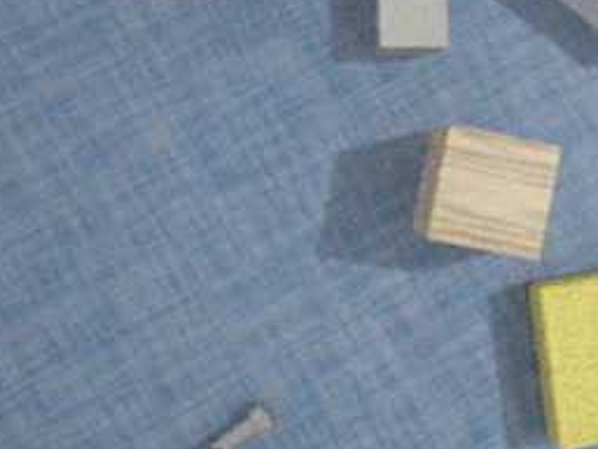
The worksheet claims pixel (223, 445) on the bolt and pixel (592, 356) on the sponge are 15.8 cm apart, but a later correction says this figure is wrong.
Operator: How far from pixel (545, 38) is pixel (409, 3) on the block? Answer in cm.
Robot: 8.9
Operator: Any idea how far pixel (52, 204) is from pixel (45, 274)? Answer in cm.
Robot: 3.8
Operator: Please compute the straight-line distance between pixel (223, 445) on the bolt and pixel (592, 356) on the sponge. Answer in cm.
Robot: 21
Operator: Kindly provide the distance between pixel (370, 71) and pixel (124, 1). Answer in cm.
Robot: 13.8
